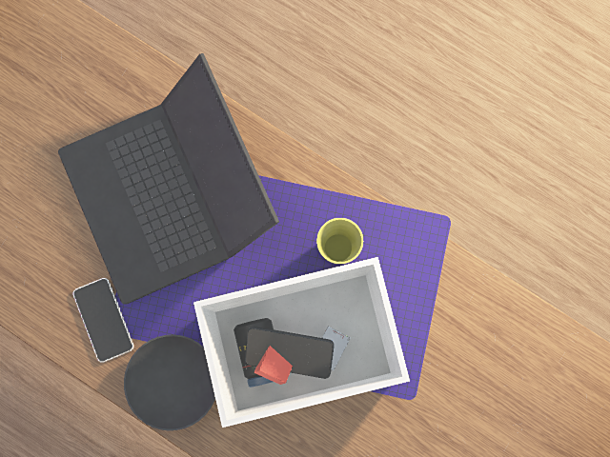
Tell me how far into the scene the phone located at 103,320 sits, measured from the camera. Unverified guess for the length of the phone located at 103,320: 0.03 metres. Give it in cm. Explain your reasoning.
Actual size: about 14.2 cm
Opposite edges: (89, 284), (117, 357)
Apparent size = sqrt((117 - 89)^2 + (357 - 284)^2) = 78 px
Focal length: about 900 px
Depth = focal length * actual size / apparent size = 900 * 14.2 / 78 = 163.8 cm
